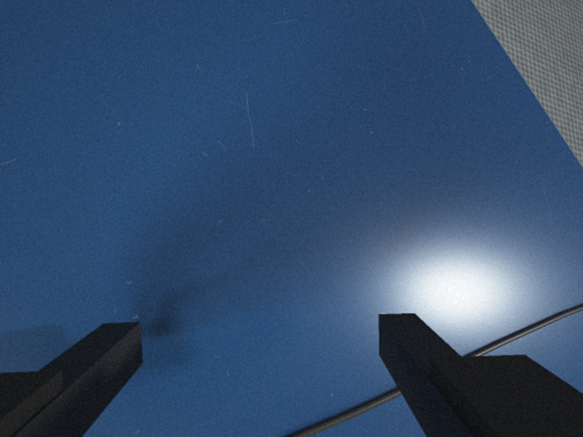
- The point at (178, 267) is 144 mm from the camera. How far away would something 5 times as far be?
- 720 mm
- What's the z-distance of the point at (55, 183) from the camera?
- 133 mm
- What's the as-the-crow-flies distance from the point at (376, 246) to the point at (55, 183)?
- 135 mm
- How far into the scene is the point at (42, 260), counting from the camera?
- 127 mm
